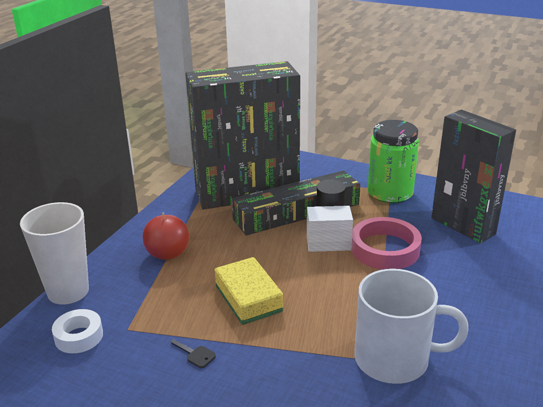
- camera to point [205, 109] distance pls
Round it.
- 96 cm.
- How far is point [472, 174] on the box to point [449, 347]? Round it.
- 29 cm.
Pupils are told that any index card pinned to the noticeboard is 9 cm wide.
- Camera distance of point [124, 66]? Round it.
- 414 cm.
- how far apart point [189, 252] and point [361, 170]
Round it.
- 36 cm.
